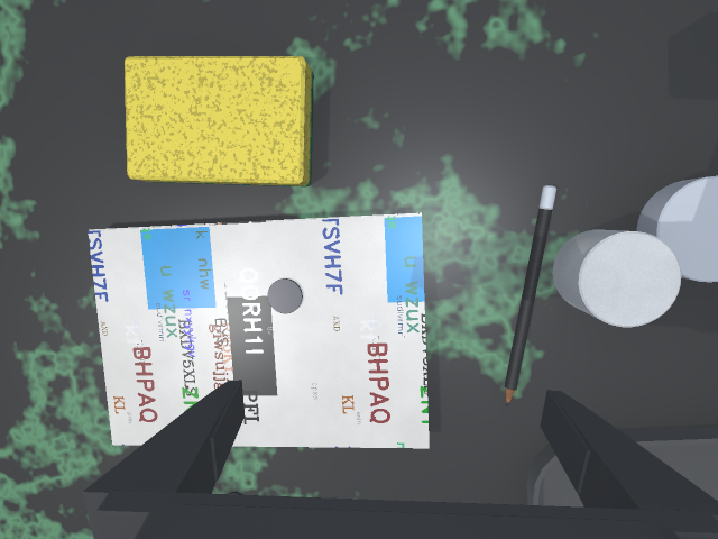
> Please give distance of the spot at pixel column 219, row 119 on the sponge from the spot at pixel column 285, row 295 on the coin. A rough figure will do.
0.11m
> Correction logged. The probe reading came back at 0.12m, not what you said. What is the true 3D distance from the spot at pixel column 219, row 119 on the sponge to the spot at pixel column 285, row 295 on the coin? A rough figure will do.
0.12m
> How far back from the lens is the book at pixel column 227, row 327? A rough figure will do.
0.3m
